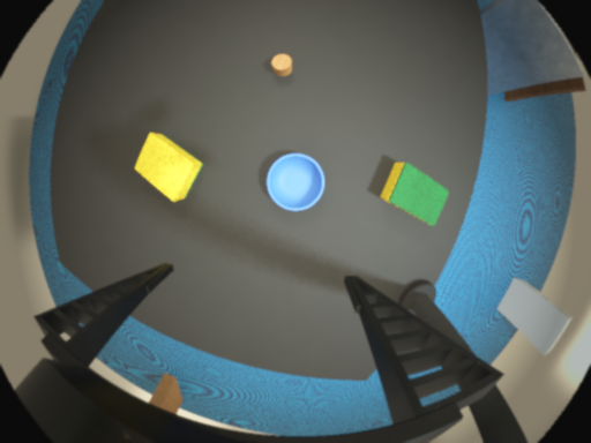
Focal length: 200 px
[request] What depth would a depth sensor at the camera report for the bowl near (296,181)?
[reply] Along the camera's viewing axis, the bowl near (296,181) is 31.1 centimetres out.
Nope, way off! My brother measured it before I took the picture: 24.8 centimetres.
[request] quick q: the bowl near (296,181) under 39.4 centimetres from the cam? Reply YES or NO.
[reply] YES
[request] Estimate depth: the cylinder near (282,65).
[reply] The distance from the camera to the cylinder near (282,65) is 19.4 centimetres.
